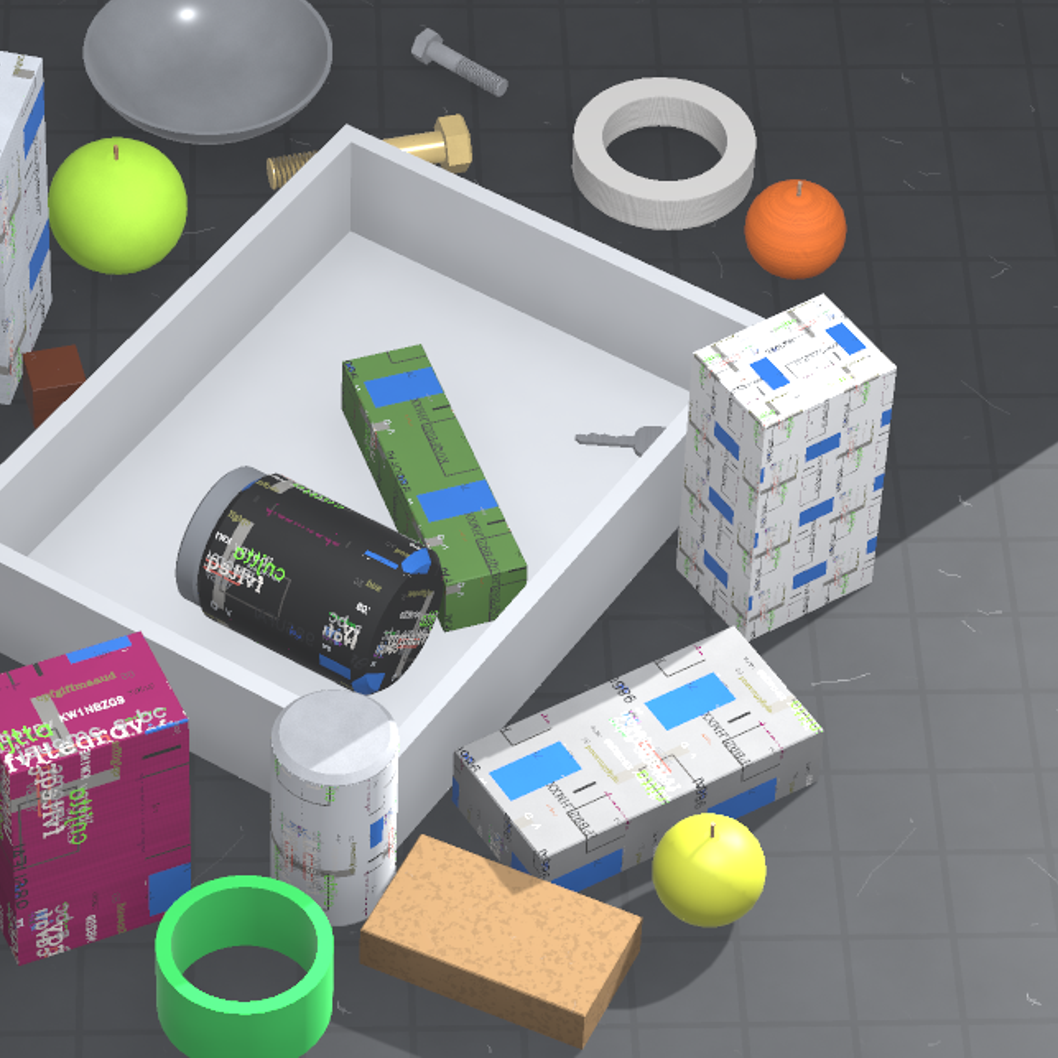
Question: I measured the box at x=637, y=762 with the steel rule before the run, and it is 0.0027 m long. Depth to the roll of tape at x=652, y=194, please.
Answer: Looks like 3.26 m.

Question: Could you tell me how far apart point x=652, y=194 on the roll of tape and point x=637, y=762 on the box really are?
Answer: Somewhere around 0.47 m.

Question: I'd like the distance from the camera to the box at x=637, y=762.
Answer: 2.91 m from the camera.

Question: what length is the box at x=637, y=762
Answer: I think there's been a mix-up: it looks like 0.19 m, not 0.0027 m.

